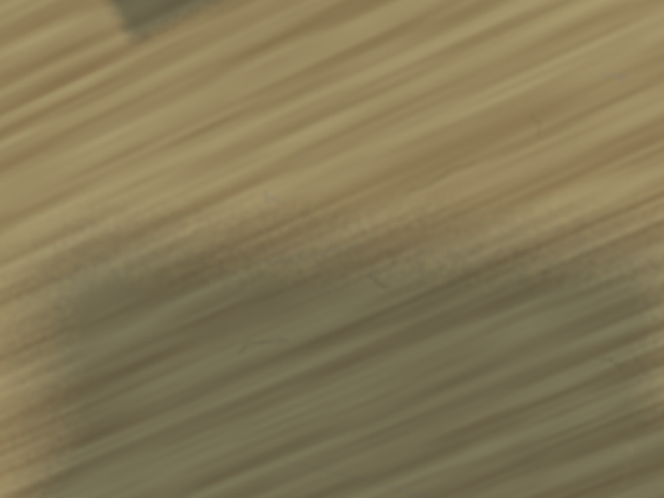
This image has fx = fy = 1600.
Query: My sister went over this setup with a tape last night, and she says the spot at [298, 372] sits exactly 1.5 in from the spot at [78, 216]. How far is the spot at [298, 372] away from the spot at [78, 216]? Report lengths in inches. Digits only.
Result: 1.5
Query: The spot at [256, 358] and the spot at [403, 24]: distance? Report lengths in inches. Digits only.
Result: 2.1
